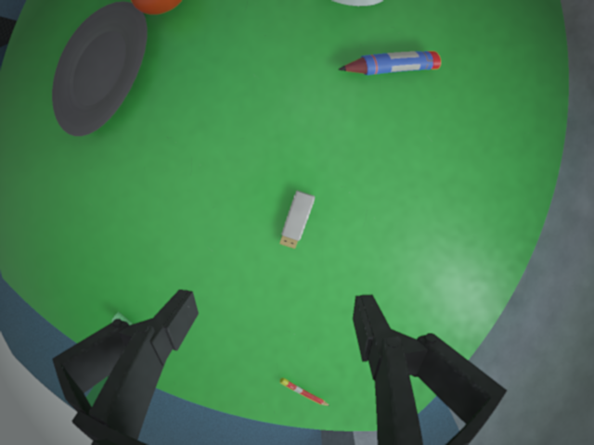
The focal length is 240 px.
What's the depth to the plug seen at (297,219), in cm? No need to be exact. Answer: About 20 centimeters.
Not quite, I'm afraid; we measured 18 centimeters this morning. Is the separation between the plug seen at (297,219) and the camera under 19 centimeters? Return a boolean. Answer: true
